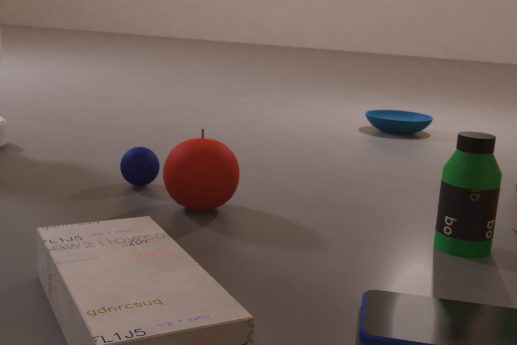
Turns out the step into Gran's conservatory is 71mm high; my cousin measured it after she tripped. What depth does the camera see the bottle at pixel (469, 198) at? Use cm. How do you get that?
Real span: about 10.5 cm
Edges: (461, 256), (477, 132)
Apparent span = sqrt((477 - 461)^2 + (256 - 132)^2) = 125 px
Focal length: about 650 px
Distance = focal length * real span / apparent span = 650 * 10.5 / 125 = 54.6 cm
